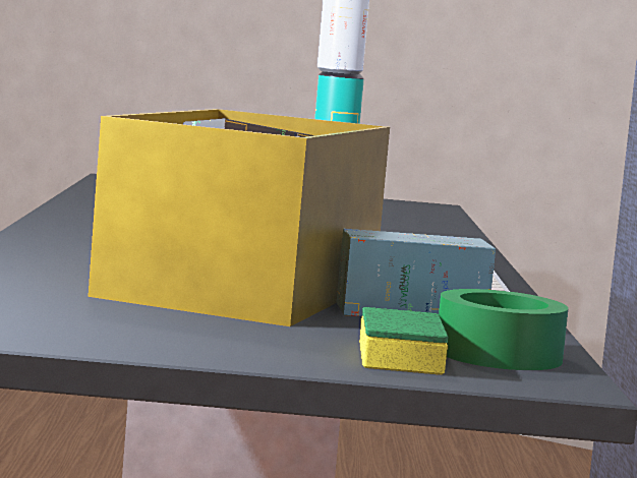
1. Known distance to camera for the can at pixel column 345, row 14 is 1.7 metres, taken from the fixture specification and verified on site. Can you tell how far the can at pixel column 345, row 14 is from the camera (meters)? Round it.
1.7 metres
